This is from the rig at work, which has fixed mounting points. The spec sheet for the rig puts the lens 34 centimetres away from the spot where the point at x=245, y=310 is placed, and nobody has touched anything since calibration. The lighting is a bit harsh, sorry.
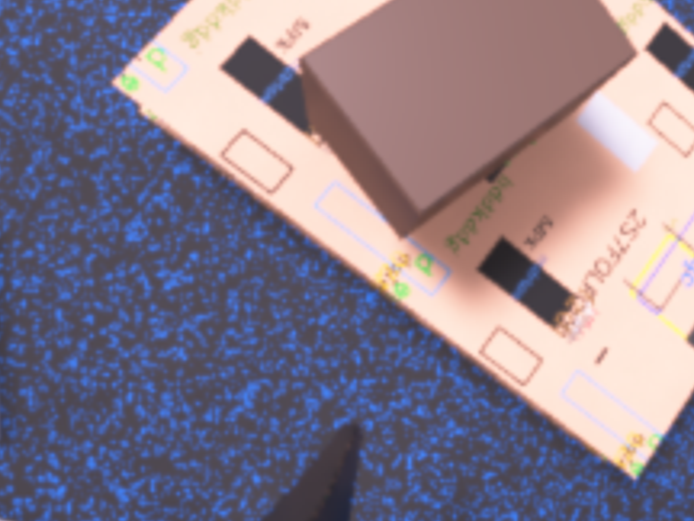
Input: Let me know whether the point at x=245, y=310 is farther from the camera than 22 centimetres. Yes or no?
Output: yes
